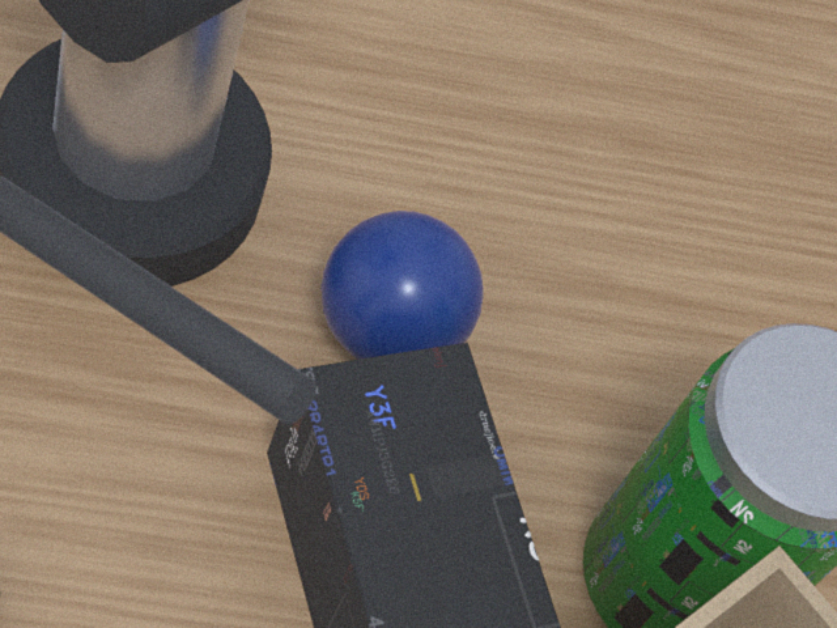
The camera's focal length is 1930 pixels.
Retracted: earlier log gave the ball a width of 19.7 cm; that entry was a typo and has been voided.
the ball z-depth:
76.1 cm
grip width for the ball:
6.5 cm
